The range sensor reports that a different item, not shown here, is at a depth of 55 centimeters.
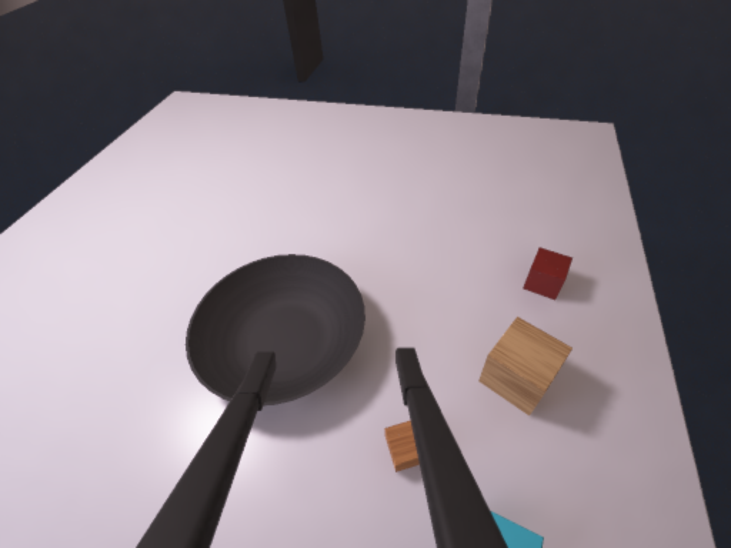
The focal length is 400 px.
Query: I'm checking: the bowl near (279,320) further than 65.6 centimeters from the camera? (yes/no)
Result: no
